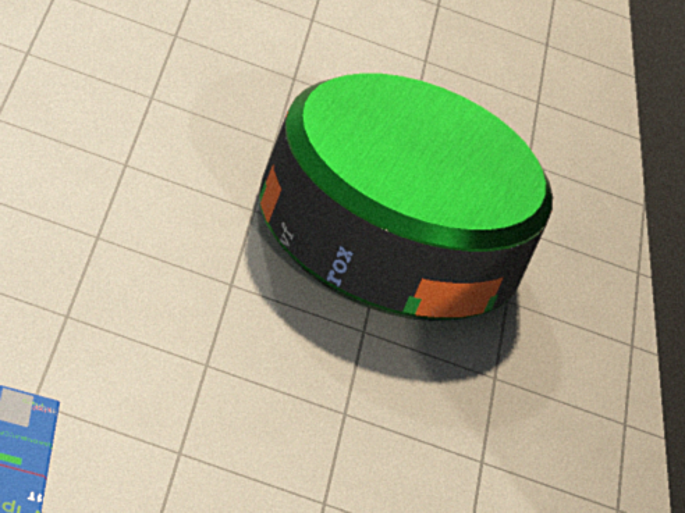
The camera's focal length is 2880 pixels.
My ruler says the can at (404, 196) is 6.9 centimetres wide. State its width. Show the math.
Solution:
True size = 6.9 cm (from the question)
So the width is 6.9 cm.
